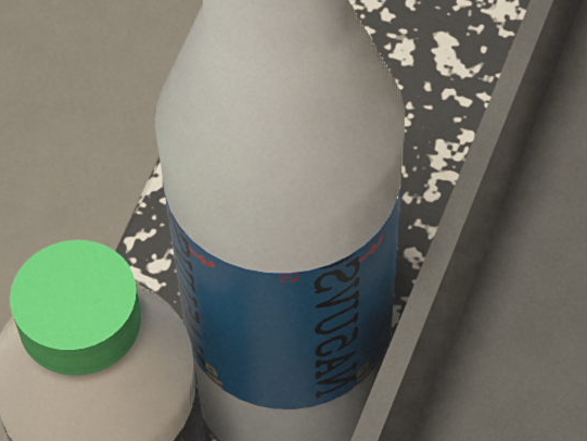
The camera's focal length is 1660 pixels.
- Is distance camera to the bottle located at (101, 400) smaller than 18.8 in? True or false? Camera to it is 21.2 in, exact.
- False.
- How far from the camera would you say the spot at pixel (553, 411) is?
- 26.4 in.
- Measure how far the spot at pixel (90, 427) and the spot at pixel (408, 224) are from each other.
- 8.9 in.
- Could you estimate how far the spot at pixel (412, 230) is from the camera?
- 28.5 in.
